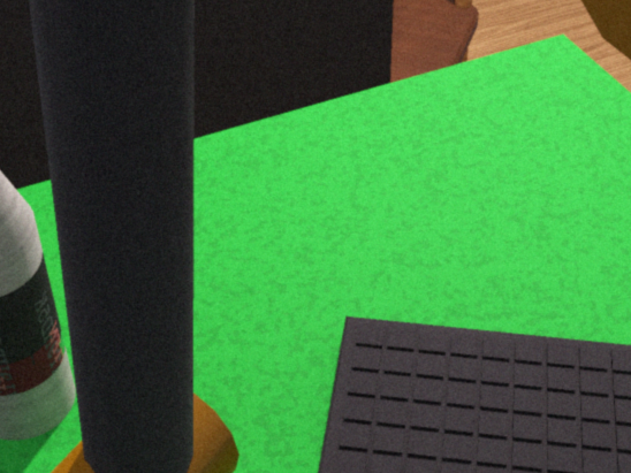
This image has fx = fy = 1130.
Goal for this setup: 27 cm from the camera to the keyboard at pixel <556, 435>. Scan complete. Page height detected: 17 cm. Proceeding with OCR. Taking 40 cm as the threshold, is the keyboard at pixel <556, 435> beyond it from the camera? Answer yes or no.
yes
